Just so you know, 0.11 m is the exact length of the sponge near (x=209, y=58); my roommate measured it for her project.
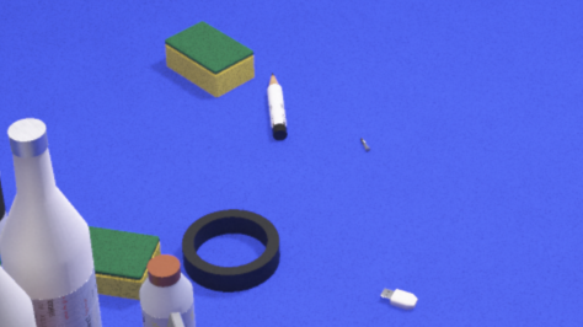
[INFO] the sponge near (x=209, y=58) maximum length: 0.11 m
